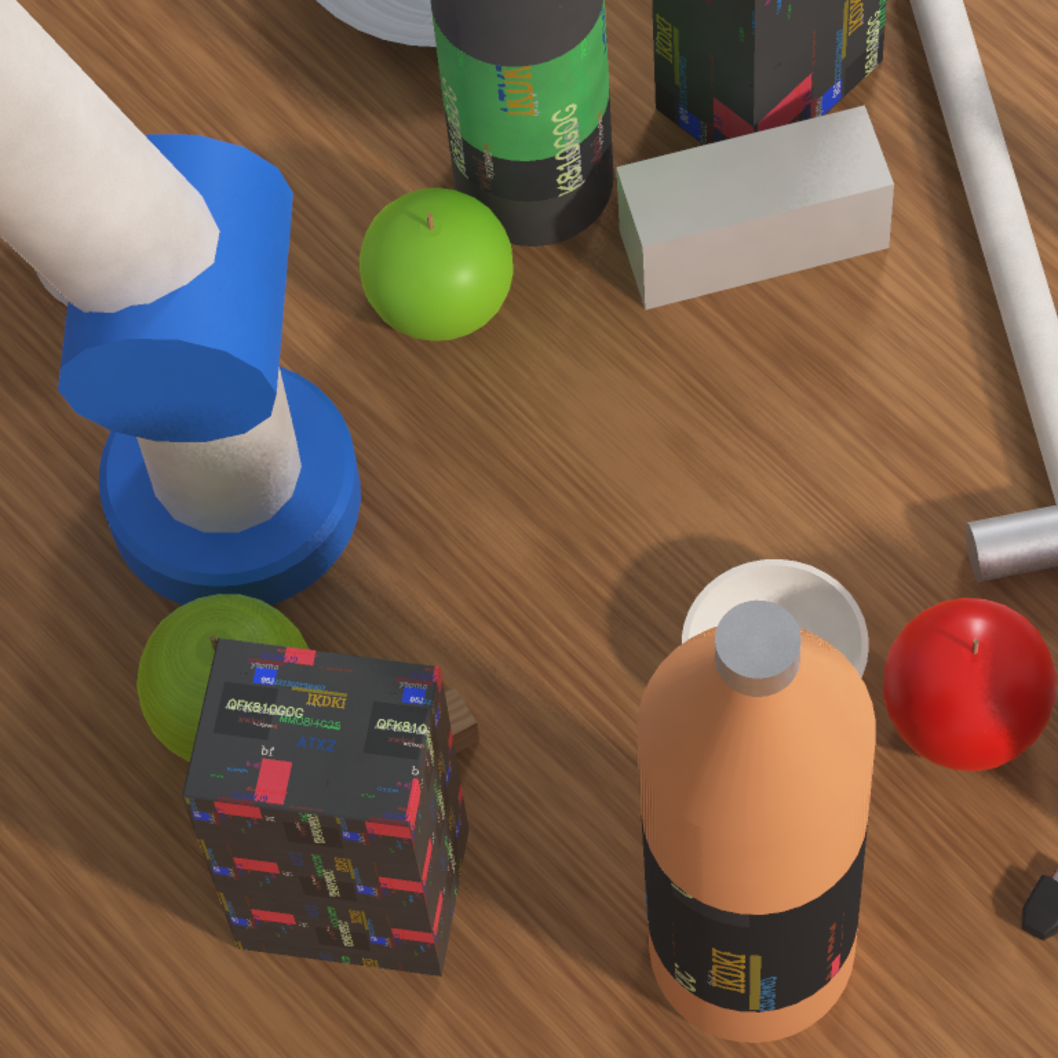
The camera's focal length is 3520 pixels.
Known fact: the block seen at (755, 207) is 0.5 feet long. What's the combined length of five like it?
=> Going by the figure you gave, it's 2.5 feet.
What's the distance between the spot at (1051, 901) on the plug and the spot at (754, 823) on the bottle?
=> 1.1 feet
